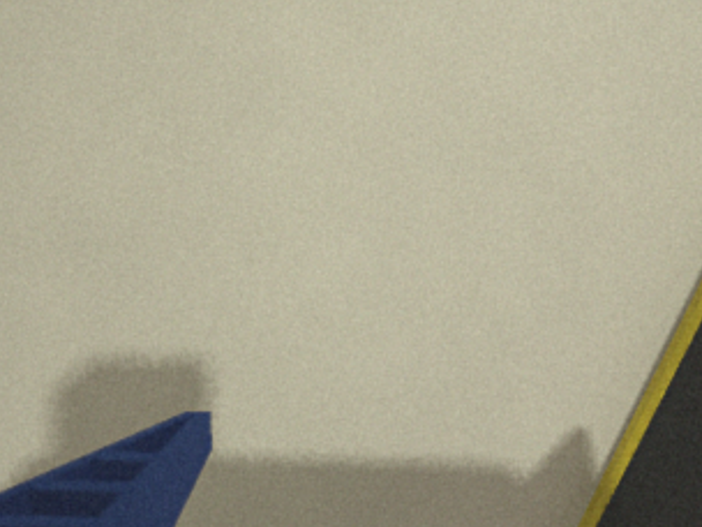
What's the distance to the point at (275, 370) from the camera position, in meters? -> 0.229 metres.
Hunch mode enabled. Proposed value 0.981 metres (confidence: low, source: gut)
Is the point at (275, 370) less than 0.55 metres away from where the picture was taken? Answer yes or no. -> Yes.
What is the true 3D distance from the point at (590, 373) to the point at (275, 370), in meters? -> 0.083 metres.
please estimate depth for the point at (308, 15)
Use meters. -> 0.203 metres.
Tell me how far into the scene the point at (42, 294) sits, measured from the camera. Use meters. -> 0.232 metres.
